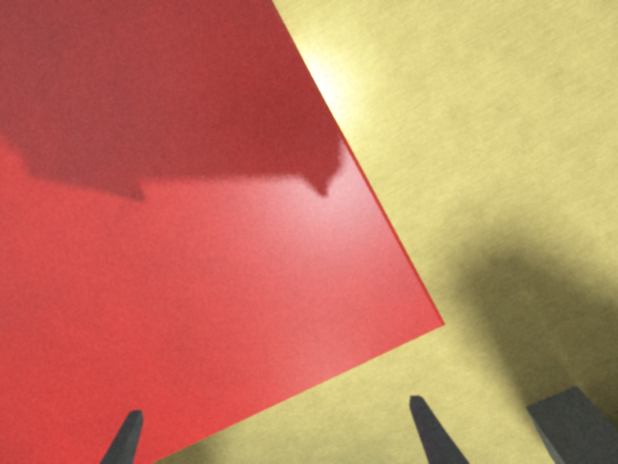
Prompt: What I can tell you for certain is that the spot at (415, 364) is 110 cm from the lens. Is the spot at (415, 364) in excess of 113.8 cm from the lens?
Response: No

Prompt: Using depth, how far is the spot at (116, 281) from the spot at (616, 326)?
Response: 121.9 cm

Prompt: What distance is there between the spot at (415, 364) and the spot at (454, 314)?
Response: 16 cm

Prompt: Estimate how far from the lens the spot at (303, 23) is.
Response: 79.8 cm

